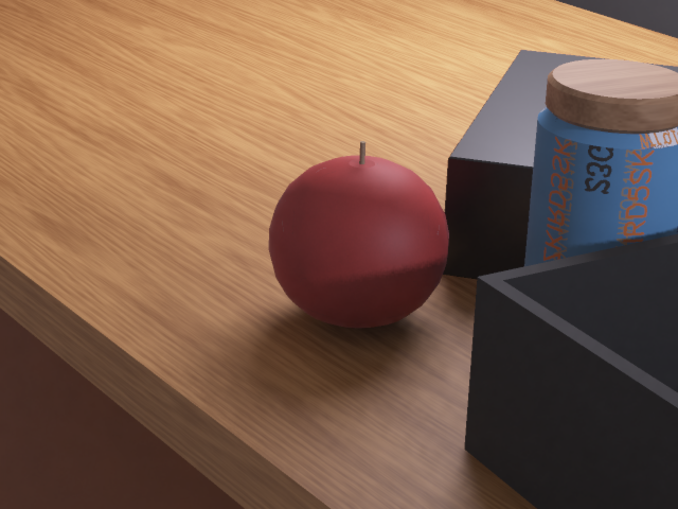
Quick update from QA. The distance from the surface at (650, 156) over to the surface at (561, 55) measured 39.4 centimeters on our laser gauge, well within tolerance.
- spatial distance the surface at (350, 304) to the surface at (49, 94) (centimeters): 55.4
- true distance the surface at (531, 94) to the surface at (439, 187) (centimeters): 10.8
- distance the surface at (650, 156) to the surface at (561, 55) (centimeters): 39.4
